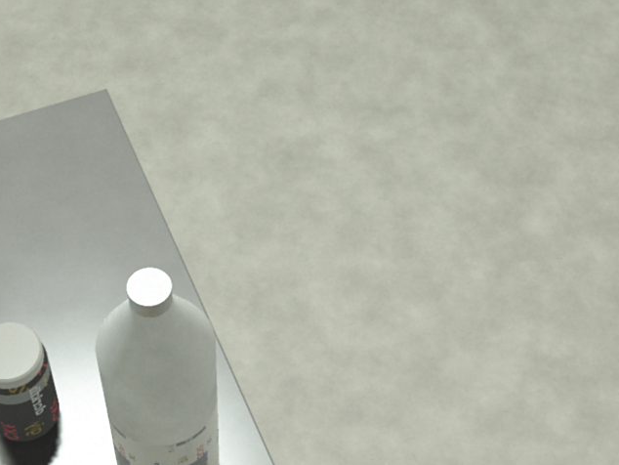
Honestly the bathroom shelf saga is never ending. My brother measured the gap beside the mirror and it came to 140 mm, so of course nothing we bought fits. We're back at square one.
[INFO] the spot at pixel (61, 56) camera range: 2308 mm
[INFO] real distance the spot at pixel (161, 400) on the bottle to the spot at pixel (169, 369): 26 mm
